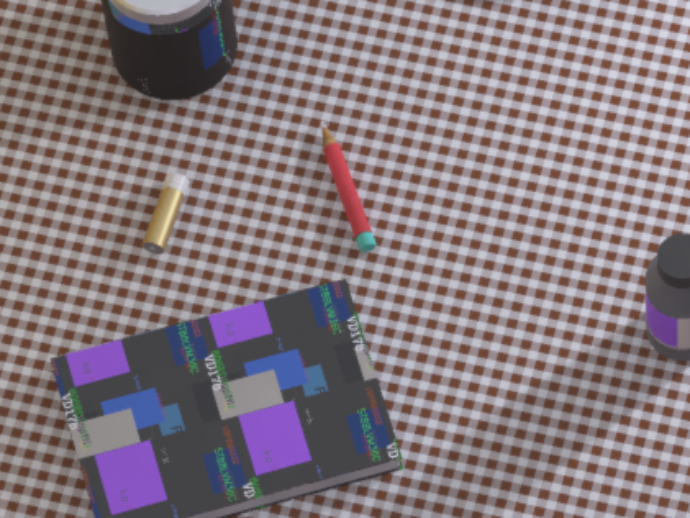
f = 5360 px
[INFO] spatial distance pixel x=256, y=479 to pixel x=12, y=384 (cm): 17
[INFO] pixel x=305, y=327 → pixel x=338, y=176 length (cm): 11
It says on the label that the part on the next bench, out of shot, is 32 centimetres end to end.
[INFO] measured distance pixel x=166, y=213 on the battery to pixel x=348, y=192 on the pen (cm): 11
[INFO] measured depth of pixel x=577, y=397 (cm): 320
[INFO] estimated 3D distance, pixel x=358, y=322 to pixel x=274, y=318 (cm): 5
